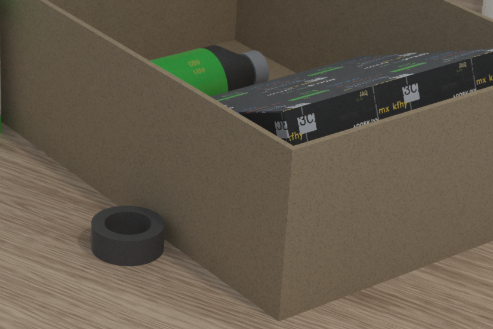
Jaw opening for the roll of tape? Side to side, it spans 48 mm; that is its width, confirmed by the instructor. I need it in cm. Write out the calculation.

Physical size ≈ 4.8 cm (your figure)
No estimate is needed, so the answer is 4.8 cm.
